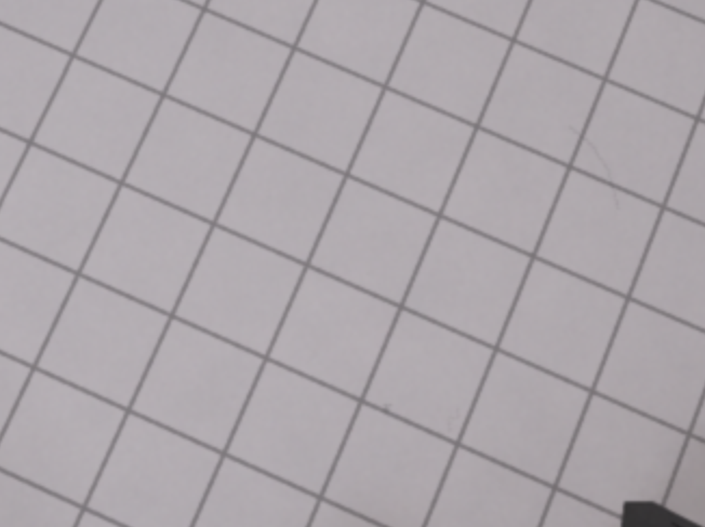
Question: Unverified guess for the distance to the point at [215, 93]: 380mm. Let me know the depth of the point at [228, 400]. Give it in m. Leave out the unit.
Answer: 0.178

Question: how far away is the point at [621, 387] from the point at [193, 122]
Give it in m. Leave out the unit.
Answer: 0.093

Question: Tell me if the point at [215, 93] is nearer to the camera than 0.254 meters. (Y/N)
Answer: Y.

